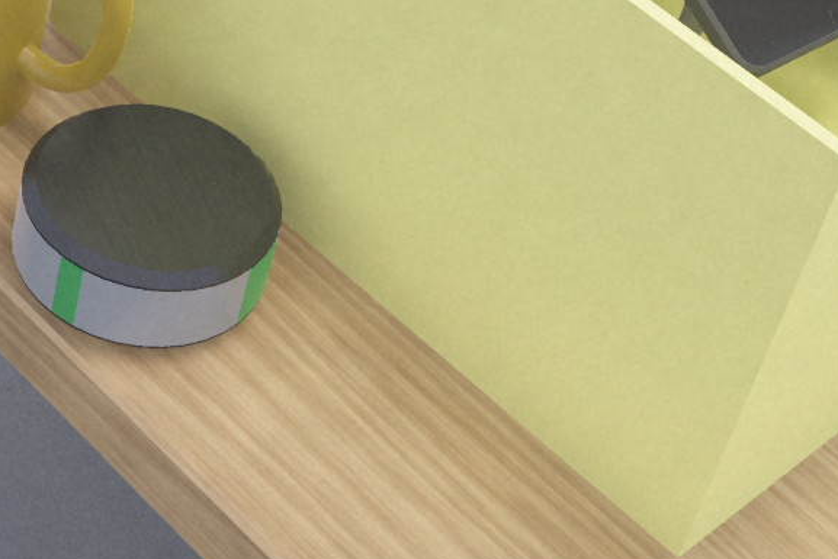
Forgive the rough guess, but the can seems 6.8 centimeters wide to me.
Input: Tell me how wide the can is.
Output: approx. 8.3 centimeters
